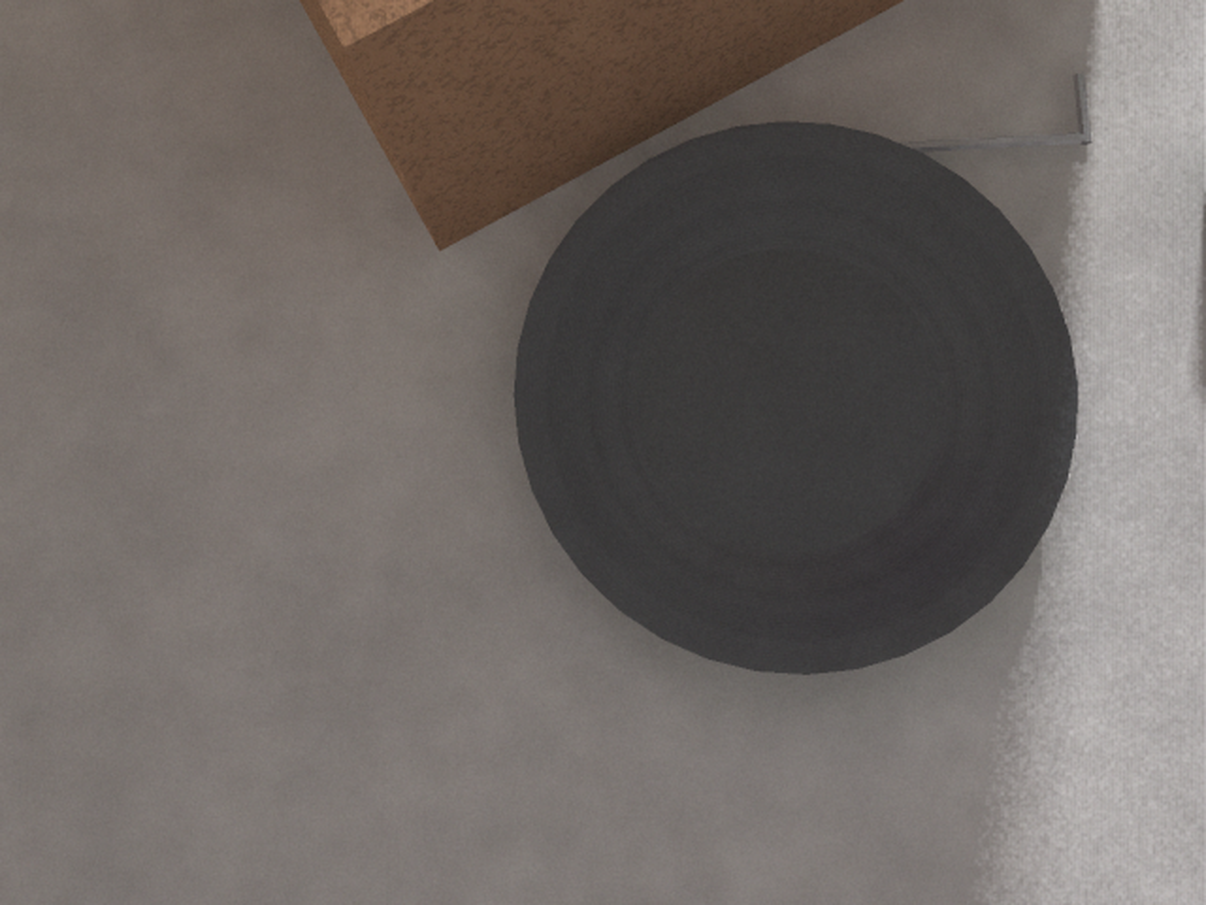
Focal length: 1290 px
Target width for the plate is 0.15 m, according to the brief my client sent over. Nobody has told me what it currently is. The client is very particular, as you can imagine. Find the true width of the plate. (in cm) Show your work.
Distance from the camera ~ 46.0 cm
Opposite edges: (515, 397), (1076, 397)
Size in pixels = 1076 - 515 = 561 px
Real size = distance from the camera * size in pixels / focal length = 46.0 * 561 / 1290 = 20.0 cm
